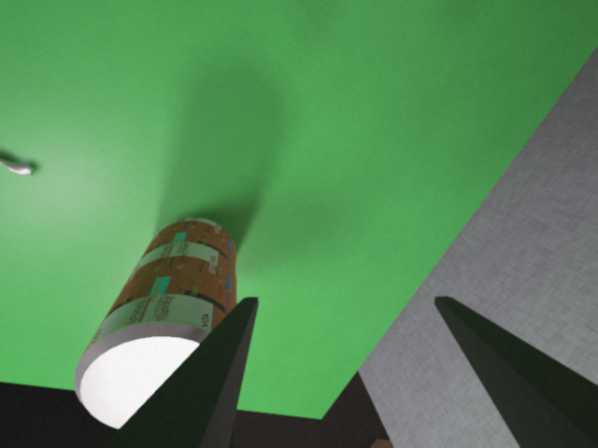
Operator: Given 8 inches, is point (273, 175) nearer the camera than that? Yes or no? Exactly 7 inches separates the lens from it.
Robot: yes
